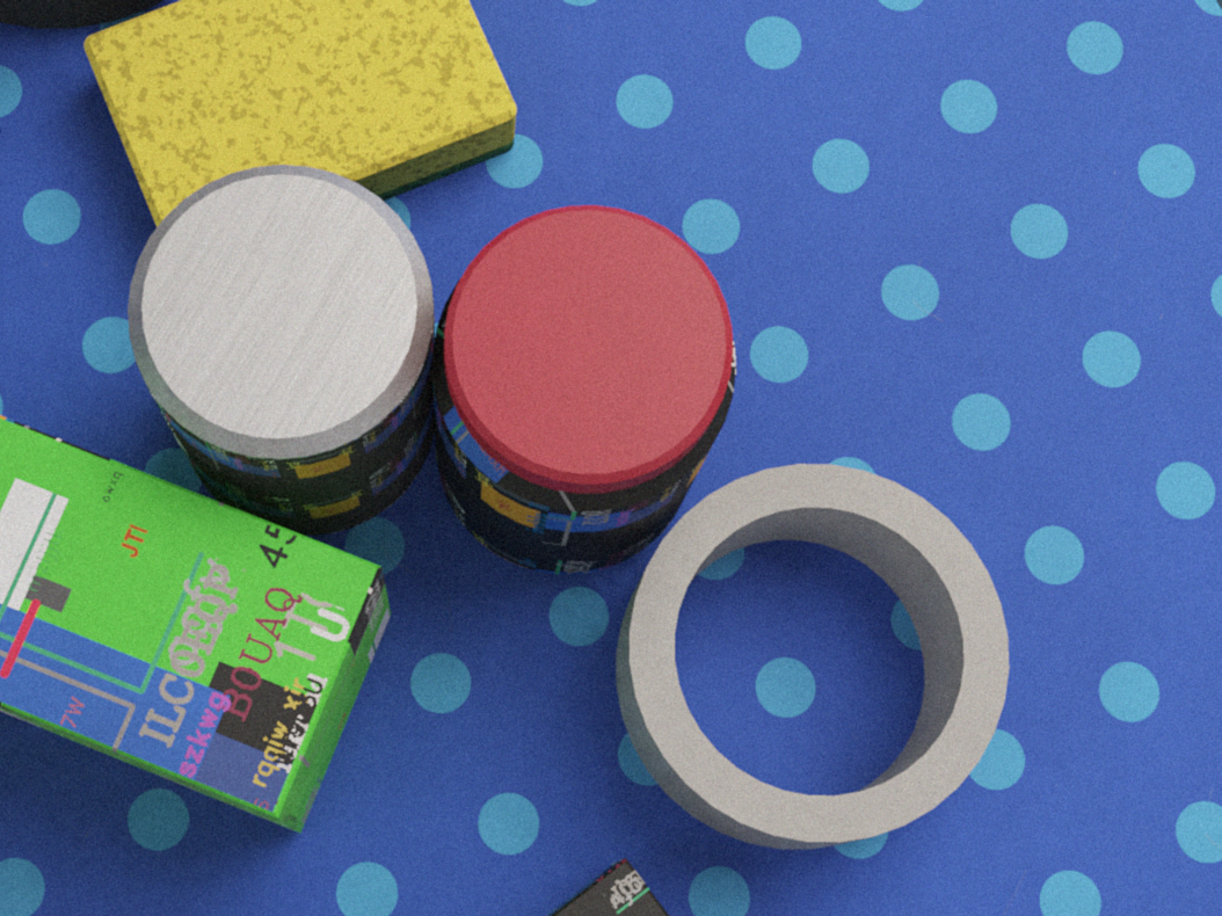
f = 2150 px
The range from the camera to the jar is 20 inches.
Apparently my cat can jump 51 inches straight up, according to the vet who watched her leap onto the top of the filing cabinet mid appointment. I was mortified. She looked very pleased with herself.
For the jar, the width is 3 inches.
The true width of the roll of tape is 4 inches.
